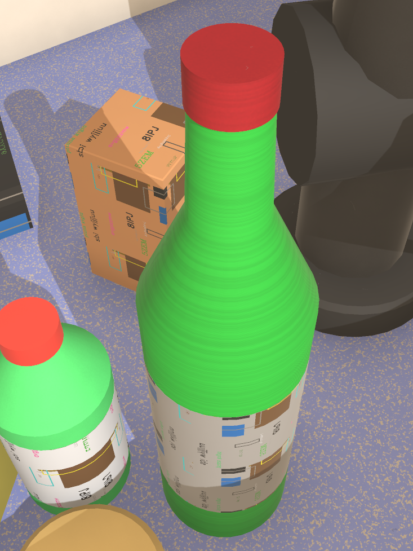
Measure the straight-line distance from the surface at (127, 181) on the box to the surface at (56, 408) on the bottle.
about 0.158 m
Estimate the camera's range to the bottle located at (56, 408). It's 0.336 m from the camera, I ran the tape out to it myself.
0.336 m
